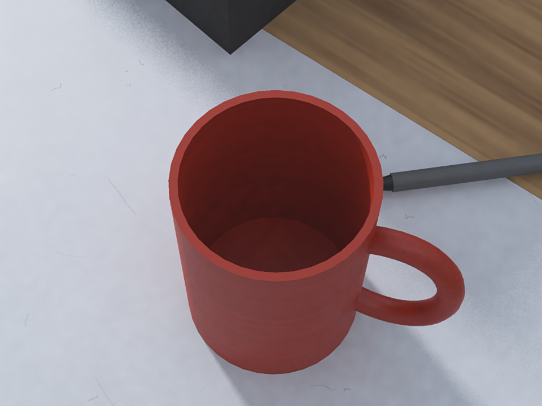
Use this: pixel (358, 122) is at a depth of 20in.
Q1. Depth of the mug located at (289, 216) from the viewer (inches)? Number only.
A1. 18.8

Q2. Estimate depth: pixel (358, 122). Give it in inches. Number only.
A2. 20

